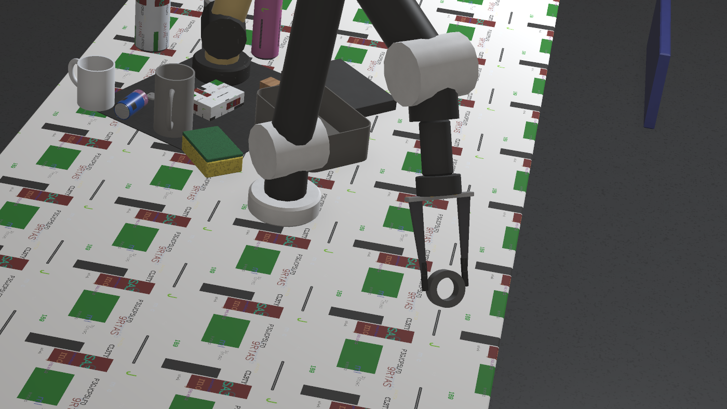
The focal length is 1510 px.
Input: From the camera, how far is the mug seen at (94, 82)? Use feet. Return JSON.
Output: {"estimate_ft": 8.6}
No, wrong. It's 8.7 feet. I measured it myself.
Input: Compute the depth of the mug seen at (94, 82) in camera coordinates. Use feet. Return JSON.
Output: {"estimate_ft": 8.7}
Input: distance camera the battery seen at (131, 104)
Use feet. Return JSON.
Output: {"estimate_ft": 8.7}
